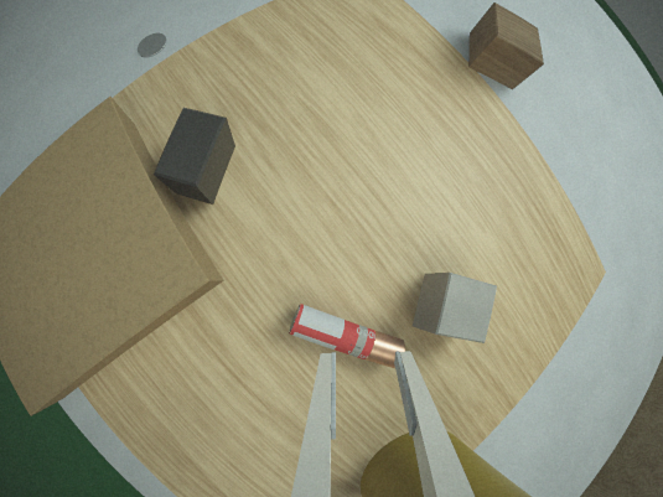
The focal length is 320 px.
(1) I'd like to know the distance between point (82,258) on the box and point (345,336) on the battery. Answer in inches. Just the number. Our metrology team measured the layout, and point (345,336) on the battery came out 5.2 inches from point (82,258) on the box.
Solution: 5.2
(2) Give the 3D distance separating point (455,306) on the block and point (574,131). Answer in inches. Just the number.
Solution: 8.5
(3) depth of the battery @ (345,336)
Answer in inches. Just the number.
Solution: 6
